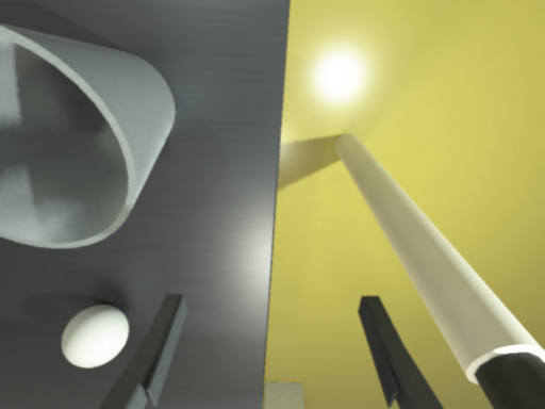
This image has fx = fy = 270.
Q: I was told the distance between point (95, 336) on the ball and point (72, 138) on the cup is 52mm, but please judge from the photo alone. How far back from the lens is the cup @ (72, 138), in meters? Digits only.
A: 0.174
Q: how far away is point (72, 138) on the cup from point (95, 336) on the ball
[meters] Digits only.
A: 0.187
